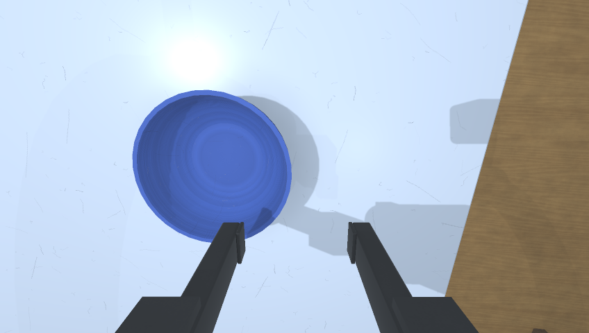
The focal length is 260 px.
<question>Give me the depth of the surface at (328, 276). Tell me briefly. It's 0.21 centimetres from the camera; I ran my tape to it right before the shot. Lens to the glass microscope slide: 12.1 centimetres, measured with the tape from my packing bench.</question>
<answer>That 0.21 centimetres doesn't fit this picture. I'd estimate 24.7 centimetres.</answer>
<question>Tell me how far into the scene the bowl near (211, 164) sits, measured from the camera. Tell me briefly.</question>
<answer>The bowl near (211, 164) sits about 21.6 centimetres away.</answer>
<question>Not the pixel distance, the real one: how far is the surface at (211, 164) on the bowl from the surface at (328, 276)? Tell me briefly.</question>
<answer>Just about 14.7 centimetres.</answer>
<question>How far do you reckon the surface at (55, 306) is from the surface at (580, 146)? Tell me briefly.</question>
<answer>approx 154.3 centimetres</answer>
